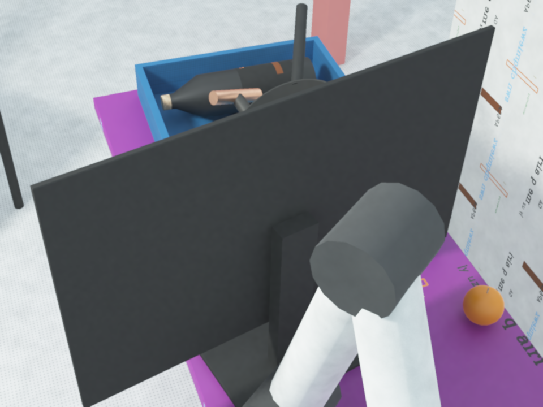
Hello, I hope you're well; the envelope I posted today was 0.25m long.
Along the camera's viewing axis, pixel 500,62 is 1.786m out.
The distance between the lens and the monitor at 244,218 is 0.99m.
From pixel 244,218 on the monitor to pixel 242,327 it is 0.206m.
